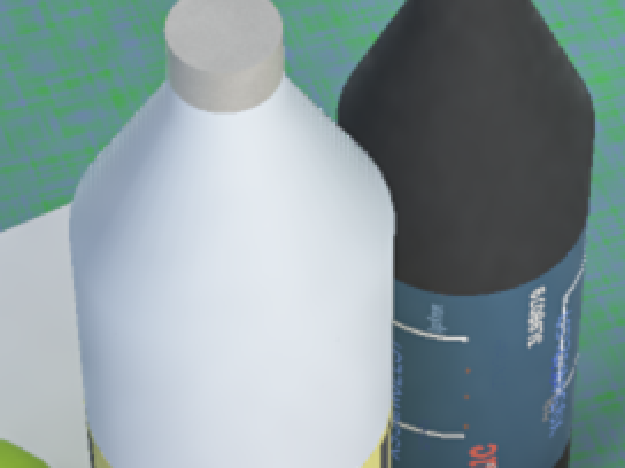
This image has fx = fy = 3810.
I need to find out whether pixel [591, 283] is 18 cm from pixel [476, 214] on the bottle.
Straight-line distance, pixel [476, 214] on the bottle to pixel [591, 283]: 23.1 cm.
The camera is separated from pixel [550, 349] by 116 cm.
